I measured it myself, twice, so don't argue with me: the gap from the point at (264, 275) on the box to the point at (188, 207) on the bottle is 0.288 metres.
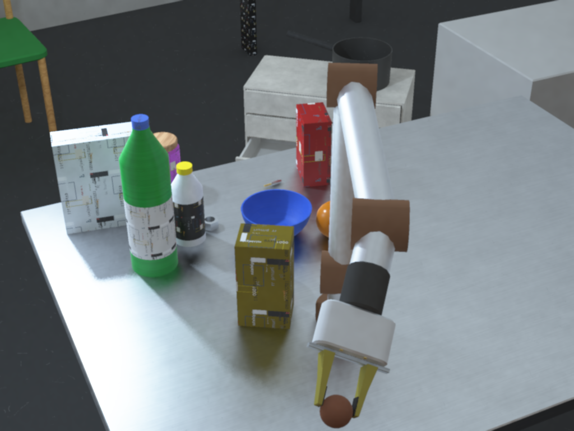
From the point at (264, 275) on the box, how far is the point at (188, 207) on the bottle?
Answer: 0.288 metres
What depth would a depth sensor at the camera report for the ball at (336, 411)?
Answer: 1.149 metres
